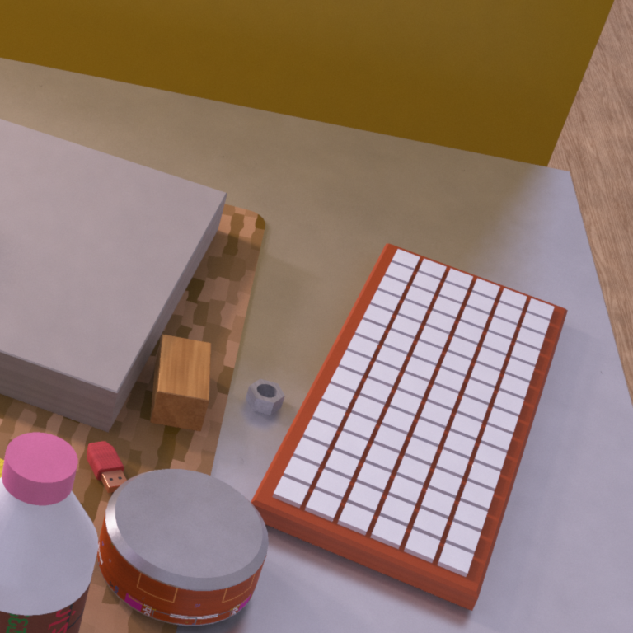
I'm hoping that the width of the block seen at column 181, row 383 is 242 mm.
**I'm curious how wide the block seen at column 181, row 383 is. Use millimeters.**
32

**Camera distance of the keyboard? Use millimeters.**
913

